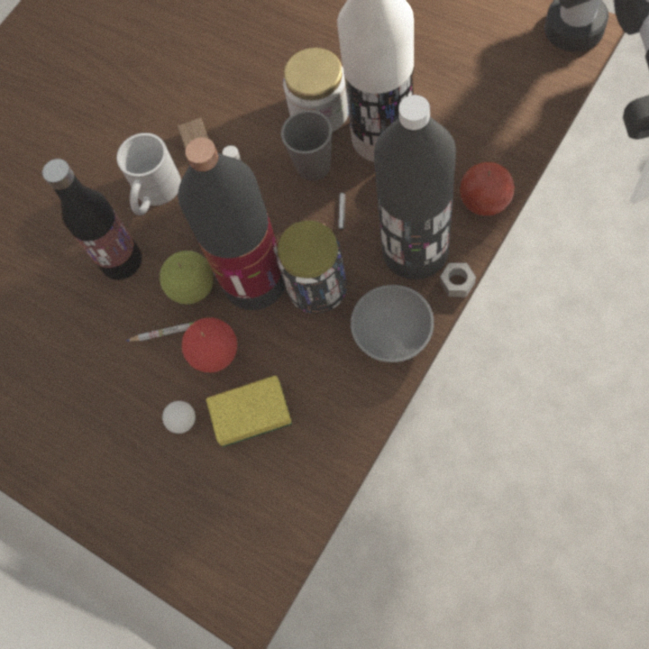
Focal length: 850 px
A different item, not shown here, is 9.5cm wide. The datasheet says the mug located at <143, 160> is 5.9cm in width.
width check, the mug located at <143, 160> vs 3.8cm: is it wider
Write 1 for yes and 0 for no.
1
